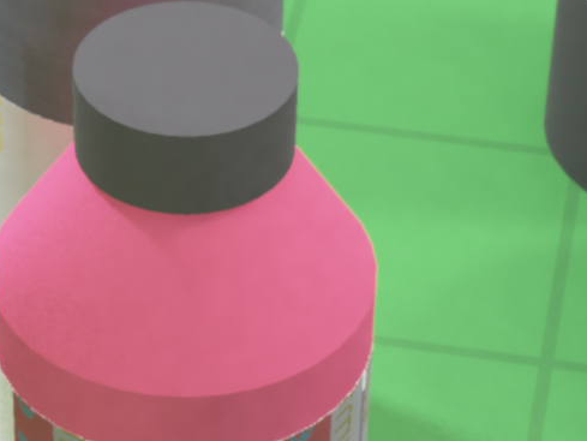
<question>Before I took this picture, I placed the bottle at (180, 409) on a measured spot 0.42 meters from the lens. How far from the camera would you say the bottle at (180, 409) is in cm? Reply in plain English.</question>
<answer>42 centimetres from the camera.</answer>
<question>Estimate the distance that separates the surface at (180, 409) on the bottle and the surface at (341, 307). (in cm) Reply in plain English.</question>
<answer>2.7 centimetres</answer>
